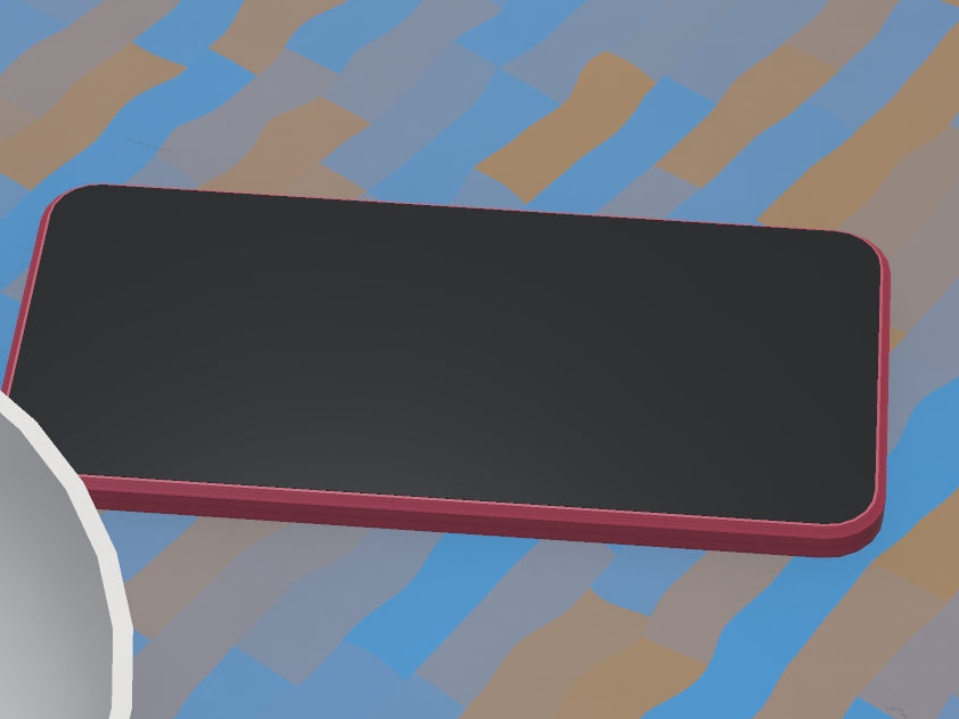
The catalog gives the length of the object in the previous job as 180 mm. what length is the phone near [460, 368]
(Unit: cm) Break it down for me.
Distance from the camera: about 69.5 cm
Endpoints: (12, 341), (887, 397)
Size in the image = sqrt((887 - 12)^2 + (397 - 341)^2) = 877 px
Focal length: about 3960 px
True size = distance from the camera * size in the image / focal length = 69.5 * 877 / 3960 = 15.4 cm
